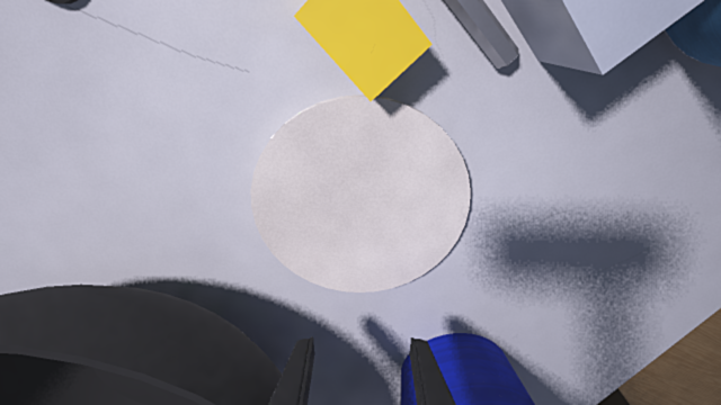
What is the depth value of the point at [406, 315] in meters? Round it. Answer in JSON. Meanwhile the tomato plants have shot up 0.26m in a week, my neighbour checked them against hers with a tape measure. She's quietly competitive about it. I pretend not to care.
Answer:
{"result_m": 0.17}
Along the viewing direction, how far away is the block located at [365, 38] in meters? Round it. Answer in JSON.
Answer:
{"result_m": 0.1}
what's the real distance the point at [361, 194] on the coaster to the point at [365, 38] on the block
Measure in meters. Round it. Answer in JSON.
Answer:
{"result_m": 0.06}
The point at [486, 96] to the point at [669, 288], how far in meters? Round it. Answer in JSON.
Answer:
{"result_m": 0.13}
